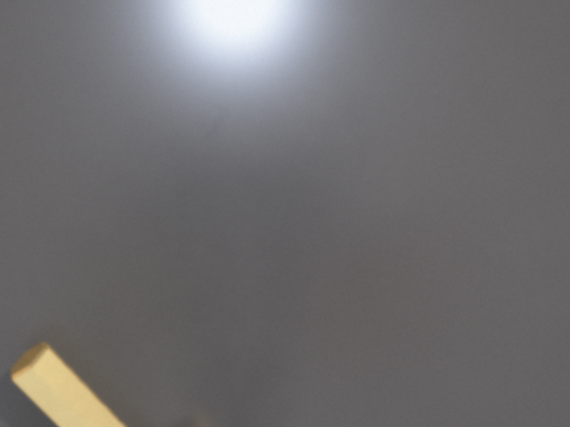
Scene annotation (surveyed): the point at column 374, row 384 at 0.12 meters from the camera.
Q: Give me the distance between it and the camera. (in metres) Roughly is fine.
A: The camera is 0.12 meters from the point at column 374, row 384.
